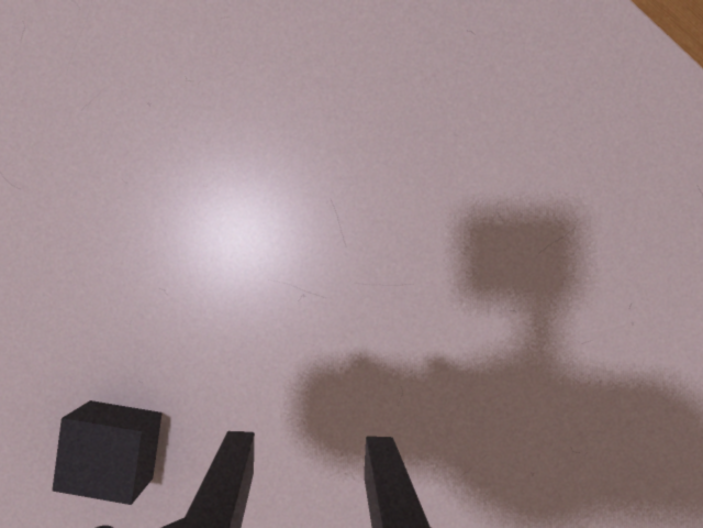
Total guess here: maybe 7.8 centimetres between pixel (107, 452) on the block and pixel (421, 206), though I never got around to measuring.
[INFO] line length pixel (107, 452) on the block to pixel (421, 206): 19.4 centimetres
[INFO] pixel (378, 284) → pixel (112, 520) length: 18.9 centimetres
